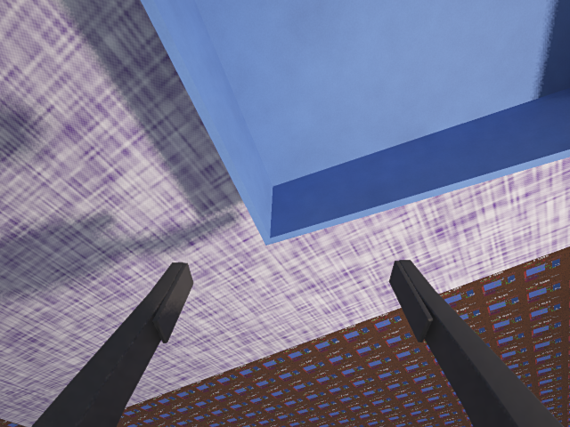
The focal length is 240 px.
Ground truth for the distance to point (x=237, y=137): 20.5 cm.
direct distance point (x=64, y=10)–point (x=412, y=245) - 46.8 cm
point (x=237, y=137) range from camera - 20.5 cm
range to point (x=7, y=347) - 47.5 cm
